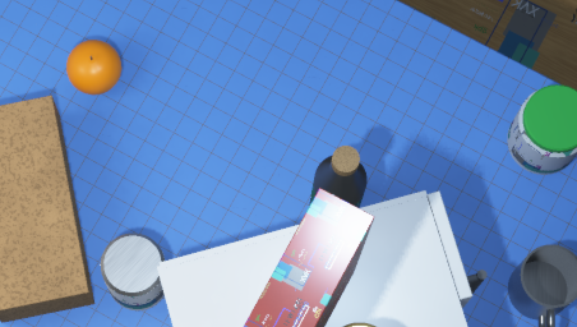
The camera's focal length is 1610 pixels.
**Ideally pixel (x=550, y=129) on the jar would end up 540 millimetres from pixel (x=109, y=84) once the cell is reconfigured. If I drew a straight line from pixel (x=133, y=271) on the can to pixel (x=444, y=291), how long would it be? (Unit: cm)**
36

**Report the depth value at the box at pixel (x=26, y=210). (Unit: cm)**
187

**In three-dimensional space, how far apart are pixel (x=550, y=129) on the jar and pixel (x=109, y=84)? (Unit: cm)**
53

